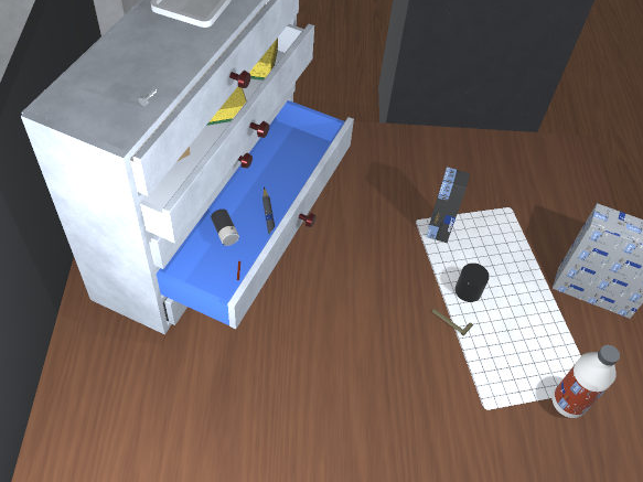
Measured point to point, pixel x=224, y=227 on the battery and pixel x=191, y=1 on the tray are 0.385 metres apart.
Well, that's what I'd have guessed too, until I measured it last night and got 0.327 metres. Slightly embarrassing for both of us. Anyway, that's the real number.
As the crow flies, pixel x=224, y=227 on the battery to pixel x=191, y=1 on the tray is 0.327 metres.
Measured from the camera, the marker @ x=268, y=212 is 1.12 metres away.
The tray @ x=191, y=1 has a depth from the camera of 0.942 metres.
